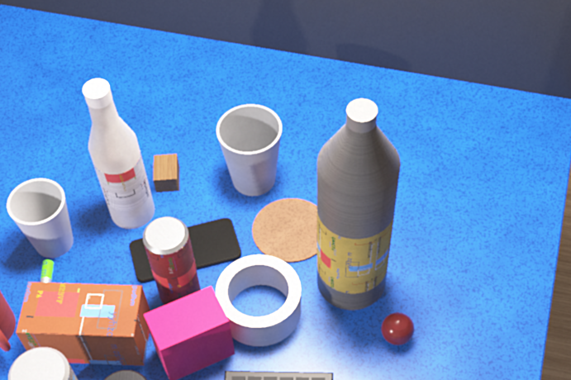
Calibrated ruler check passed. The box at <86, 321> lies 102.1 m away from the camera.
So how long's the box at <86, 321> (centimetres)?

approx. 14.9 centimetres

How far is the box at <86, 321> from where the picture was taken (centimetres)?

About 102.1 centimetres, going by the photo. Is 102.1 m a typo?

